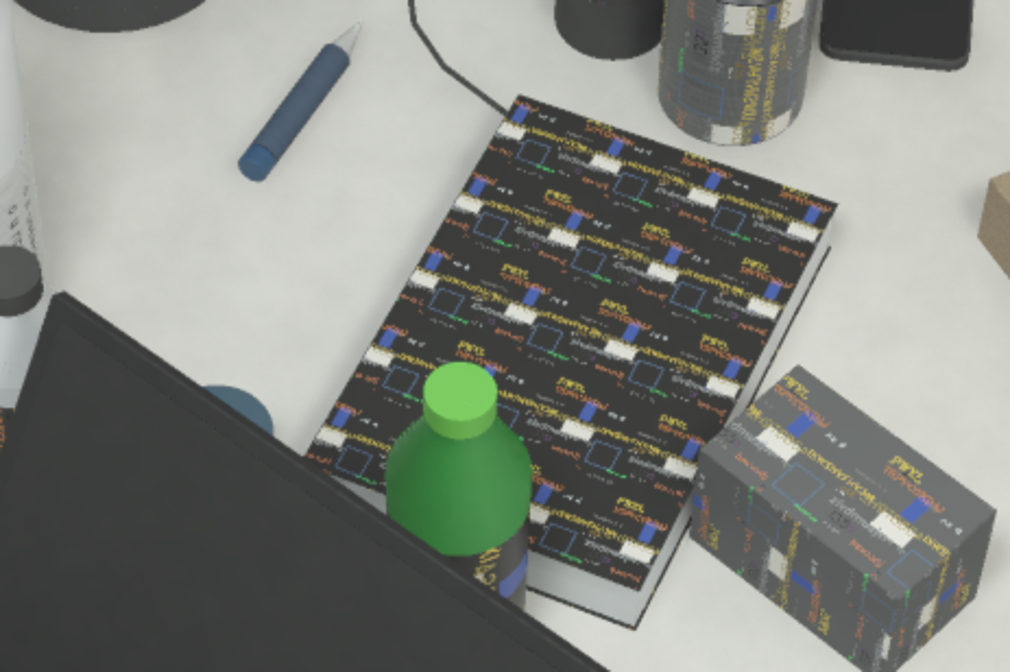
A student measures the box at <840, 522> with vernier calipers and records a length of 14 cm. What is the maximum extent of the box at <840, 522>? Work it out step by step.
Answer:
Physical span = 14.0 cm (your figure)
There's nothing to calculate: the length is 14.0 cm.
